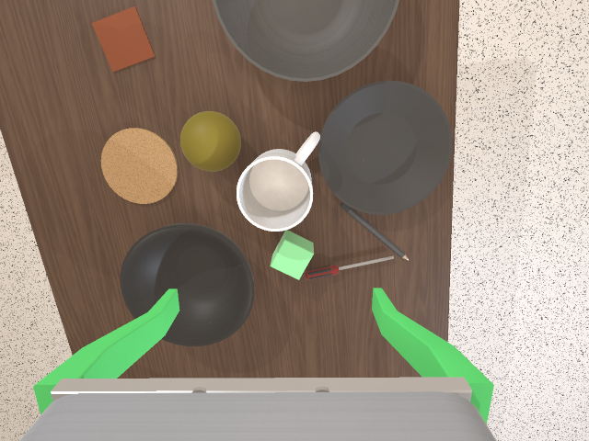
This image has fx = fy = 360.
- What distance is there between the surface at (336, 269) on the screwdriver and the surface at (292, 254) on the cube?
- 70 millimetres
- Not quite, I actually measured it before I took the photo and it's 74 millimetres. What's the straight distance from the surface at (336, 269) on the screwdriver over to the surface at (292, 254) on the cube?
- 74 millimetres
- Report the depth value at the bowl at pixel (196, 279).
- 514 millimetres
